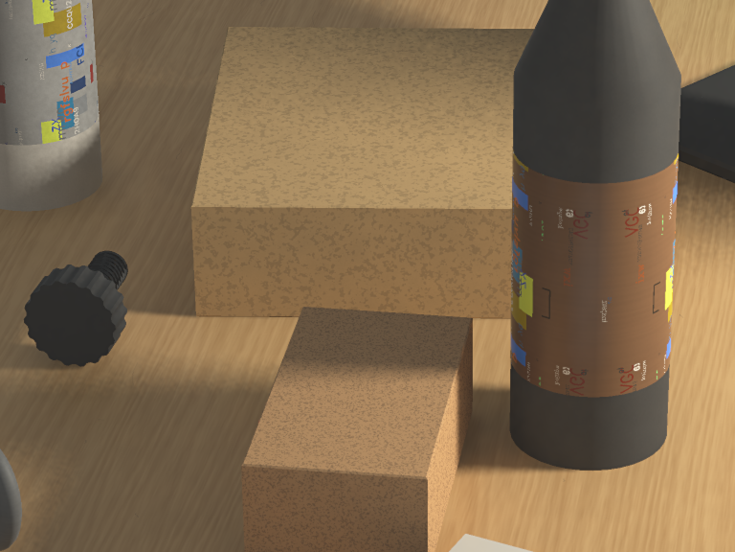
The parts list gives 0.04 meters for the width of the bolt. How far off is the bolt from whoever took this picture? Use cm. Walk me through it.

Real size: about 4.0 cm (as stated)
Endpoints: (25, 306), (126, 309)
Size in pixels = sqrt((126 - 25)^2 + (309 - 306)^2) = 101 px
Focal length: about 3000 px
Depth = focal length * real size / size in pixels = 3000 * 4.0 / 101 = 118.8 cm
